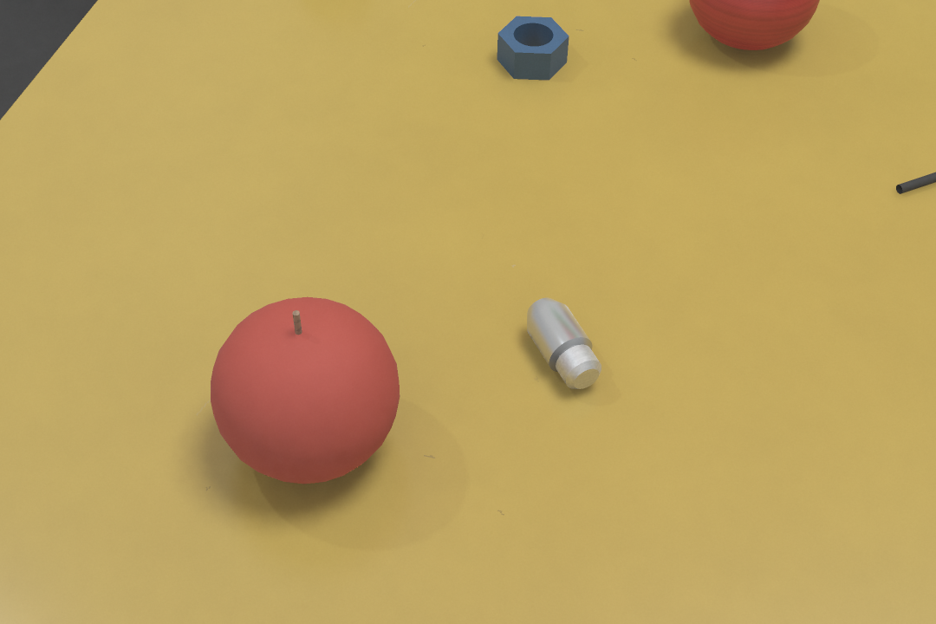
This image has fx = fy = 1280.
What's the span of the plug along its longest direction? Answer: About 4.3 cm.
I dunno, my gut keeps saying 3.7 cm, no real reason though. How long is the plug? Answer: About 4.3 cm.
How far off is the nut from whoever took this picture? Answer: About 65.9 cm.
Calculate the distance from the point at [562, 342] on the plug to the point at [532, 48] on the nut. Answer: About 20.3 cm.
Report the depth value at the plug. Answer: About 52 cm.
